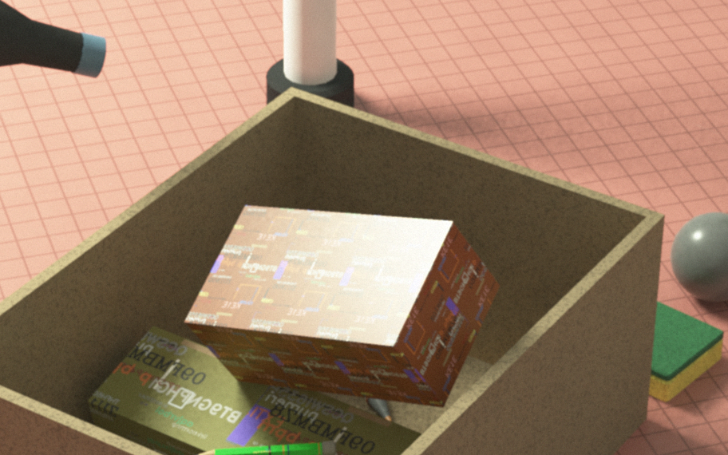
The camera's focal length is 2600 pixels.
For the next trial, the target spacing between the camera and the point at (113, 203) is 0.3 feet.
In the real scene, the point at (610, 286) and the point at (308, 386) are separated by 0.7 feet, point to point.
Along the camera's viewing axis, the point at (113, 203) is 6.7 feet out.
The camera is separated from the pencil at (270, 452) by 5.4 feet.
